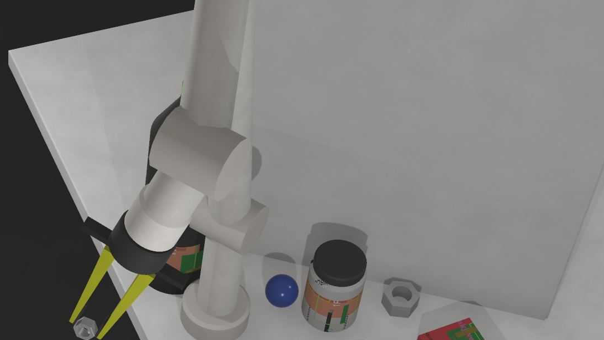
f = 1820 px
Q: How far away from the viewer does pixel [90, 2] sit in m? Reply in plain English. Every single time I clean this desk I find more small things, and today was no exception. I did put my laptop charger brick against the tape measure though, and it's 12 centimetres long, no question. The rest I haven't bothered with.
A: The z-distance from the camera to pixel [90, 2] is 3.55m.
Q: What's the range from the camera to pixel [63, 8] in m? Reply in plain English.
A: Relative to the camera, pixel [63, 8] sits at a depth of 3.53m.
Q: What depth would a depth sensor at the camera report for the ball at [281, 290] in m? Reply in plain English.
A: The z-distance from the camera to the ball at [281, 290] is 2.14m.
